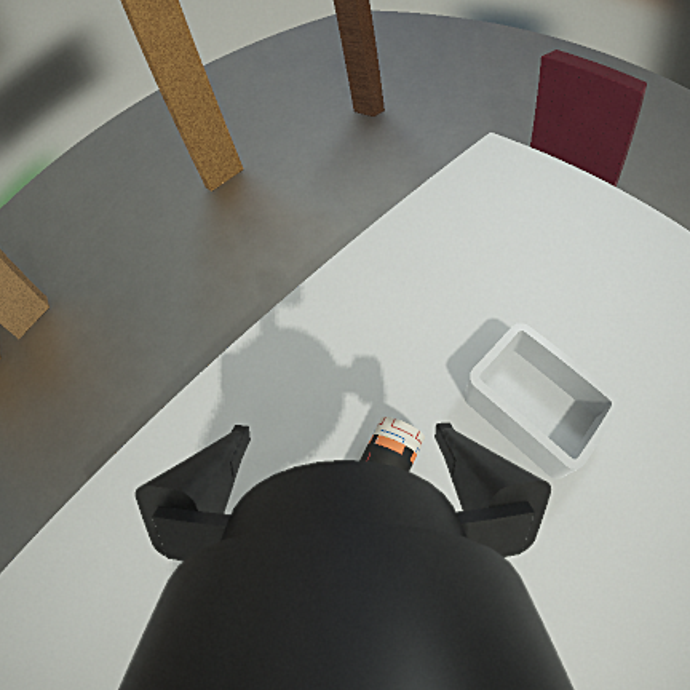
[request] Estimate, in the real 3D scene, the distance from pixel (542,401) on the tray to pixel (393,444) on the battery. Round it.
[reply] Just about 0.12 m.
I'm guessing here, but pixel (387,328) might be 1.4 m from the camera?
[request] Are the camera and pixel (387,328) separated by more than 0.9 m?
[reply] No.
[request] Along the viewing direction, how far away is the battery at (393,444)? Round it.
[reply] 0.23 m, roughly.
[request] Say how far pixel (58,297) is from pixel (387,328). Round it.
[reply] That's roughly 1.91 m.
